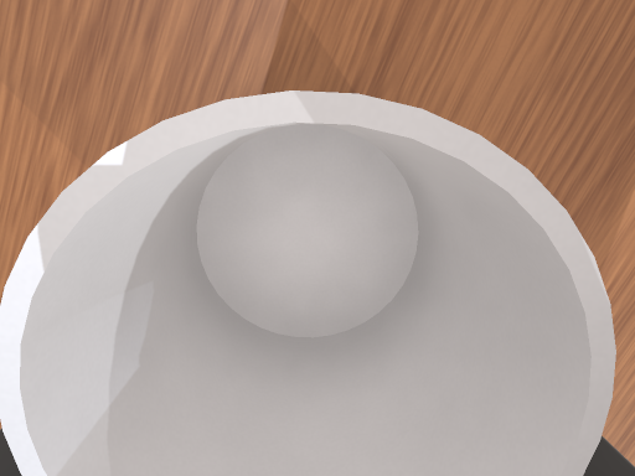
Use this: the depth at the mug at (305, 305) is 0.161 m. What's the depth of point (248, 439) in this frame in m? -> 0.107
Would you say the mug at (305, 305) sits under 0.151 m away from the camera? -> no
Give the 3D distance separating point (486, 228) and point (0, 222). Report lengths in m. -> 0.172
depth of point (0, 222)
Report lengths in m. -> 0.154
